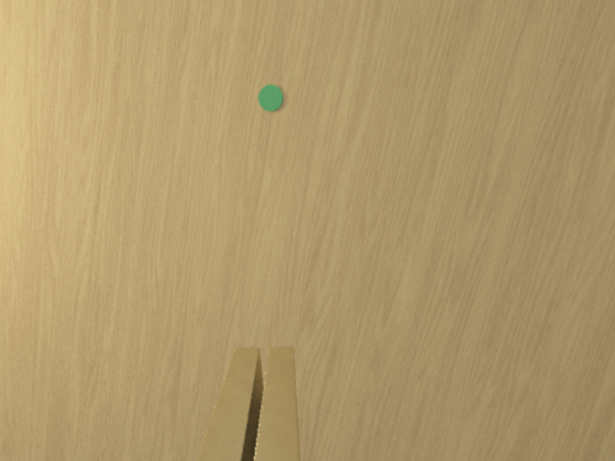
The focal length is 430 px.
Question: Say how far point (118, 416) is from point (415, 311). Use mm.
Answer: Roughly 324 millimetres

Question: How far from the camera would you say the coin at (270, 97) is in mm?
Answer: Roughly 350 millimetres

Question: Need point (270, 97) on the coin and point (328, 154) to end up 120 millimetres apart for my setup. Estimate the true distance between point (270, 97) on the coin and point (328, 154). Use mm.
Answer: Roughly 66 millimetres

